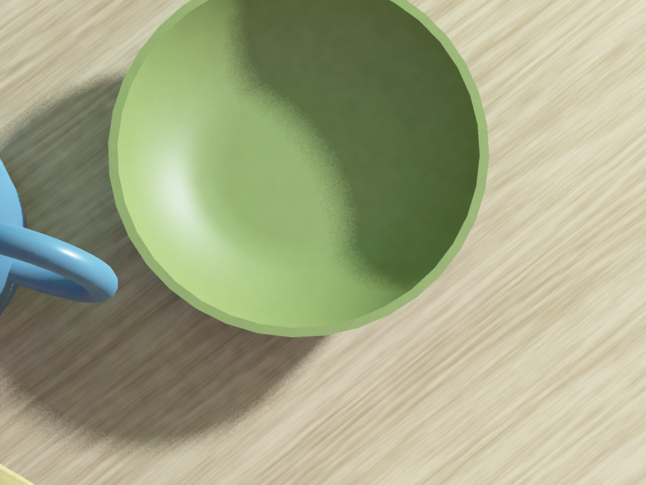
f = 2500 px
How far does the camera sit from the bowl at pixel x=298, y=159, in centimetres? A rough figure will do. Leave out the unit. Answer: 82
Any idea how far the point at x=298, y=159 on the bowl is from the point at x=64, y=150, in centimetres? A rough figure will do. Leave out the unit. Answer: 8
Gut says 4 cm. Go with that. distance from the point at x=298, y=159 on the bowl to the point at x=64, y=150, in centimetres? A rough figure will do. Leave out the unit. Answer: 8
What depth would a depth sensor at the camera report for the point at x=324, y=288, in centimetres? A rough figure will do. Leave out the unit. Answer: 80
